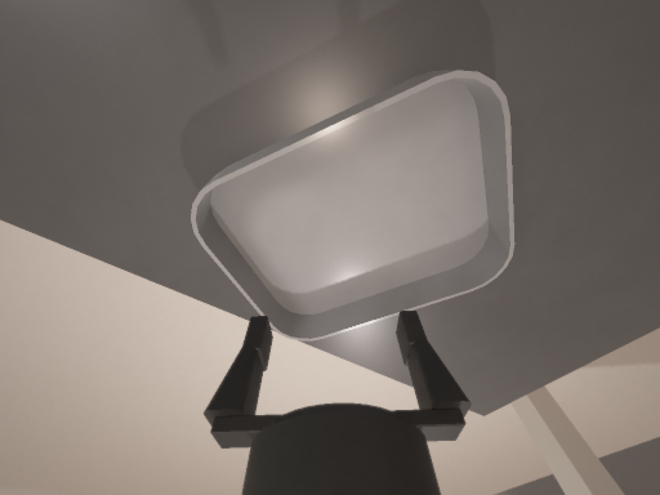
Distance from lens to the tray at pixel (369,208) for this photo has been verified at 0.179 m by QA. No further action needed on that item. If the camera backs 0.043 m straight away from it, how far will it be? That comes to 0.222 m.
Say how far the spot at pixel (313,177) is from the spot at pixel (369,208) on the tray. 0.043 m
